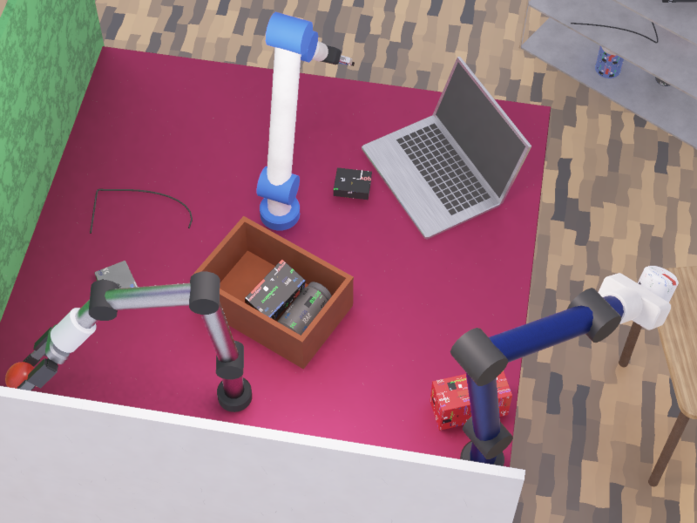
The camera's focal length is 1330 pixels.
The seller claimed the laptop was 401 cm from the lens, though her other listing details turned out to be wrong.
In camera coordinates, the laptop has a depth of 327 cm.
